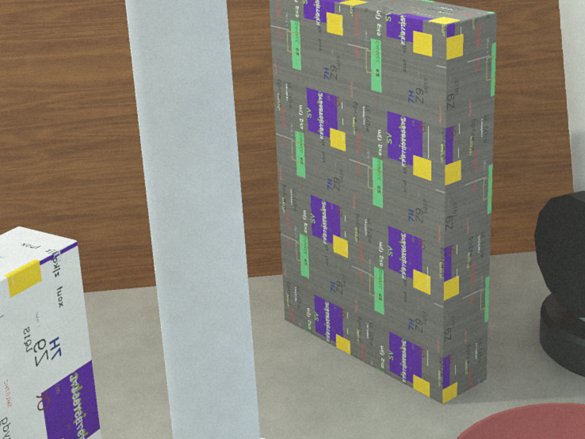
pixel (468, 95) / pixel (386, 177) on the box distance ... 10 cm
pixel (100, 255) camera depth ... 116.9 cm
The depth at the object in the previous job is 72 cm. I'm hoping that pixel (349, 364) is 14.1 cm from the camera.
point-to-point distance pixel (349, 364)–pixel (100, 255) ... 34.7 cm
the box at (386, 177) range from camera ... 85.9 cm
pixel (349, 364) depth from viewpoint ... 94.8 cm
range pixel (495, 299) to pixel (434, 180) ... 27 cm
